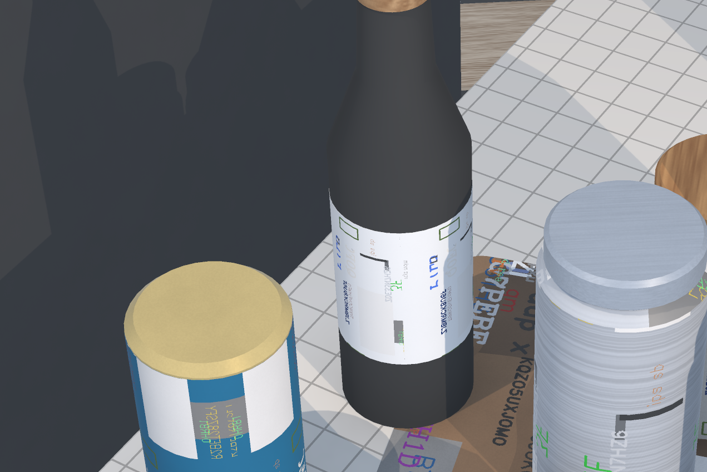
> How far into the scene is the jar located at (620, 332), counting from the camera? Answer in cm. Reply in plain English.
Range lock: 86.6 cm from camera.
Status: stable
The depth is 86.6 centimeters.
